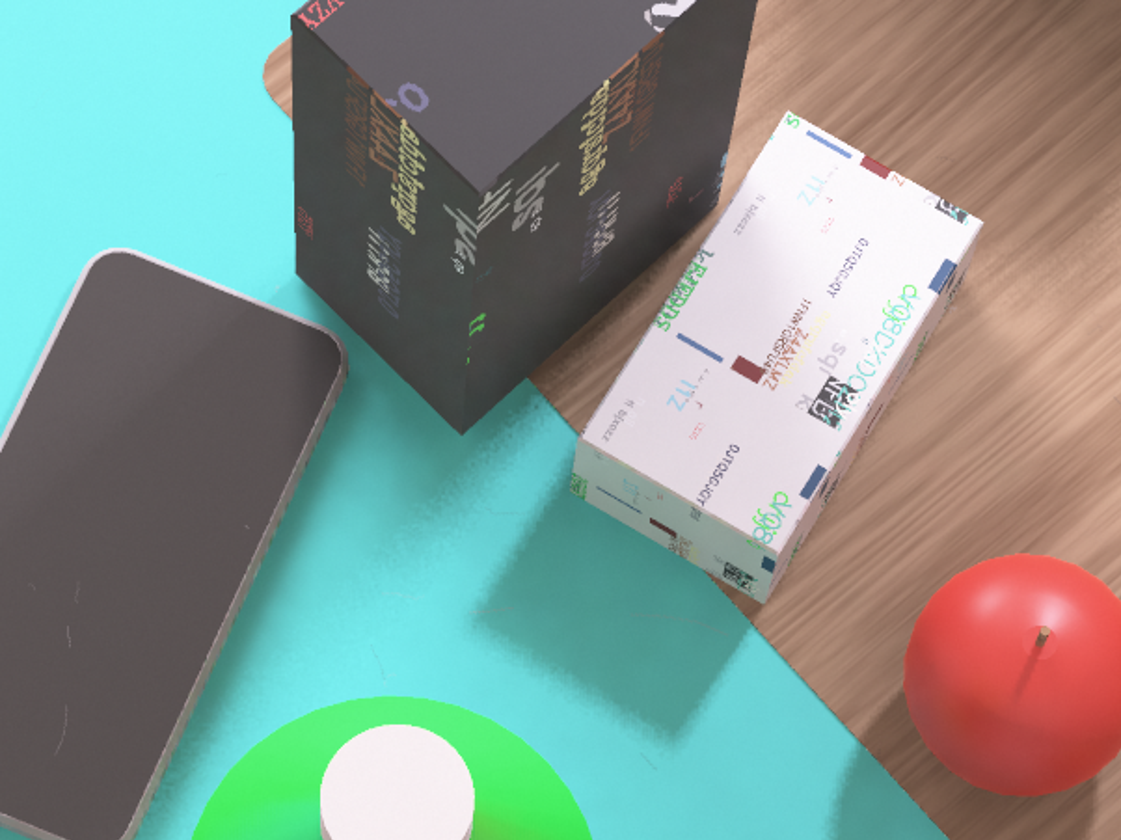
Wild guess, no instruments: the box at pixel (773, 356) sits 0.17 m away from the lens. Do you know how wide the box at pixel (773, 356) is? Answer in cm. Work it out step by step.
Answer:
Distance from the camera ≈ 128.6 cm
Endpoints: (672, 292), (878, 419)
Size in the image = √((878 − 672)² + (419 − 292)²) = 242 px
Focal length ≈ 4910 px
Real size = distance from the camera × size in the image / focal length = 128.6 × 242 / 4910 = 6.3 cm
